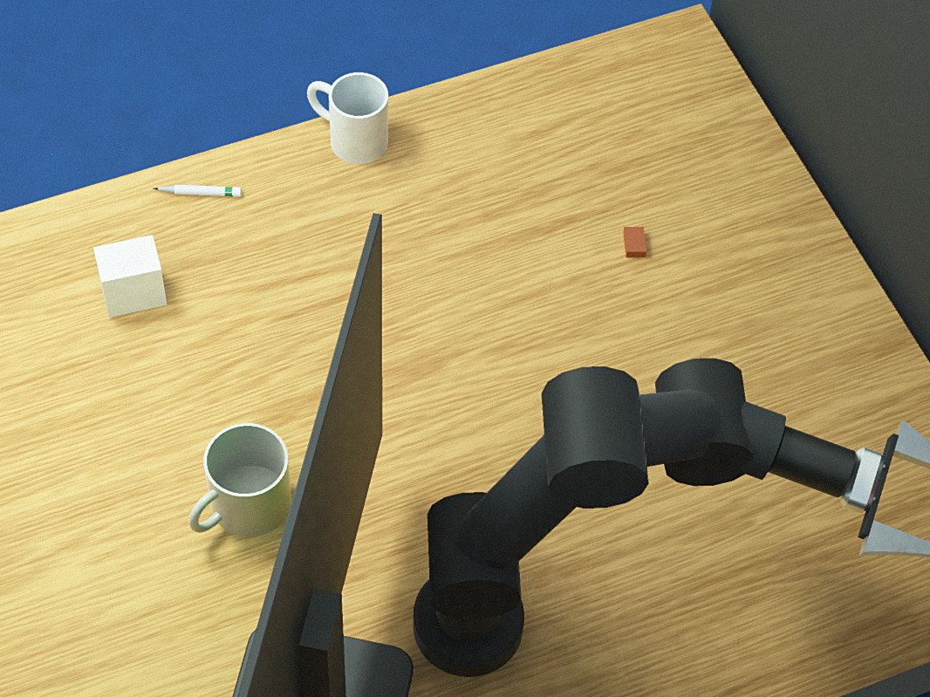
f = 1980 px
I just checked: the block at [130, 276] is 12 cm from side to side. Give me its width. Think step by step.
Actual span ≈ 12.0 cm, as given
So the width is 12.0 cm.
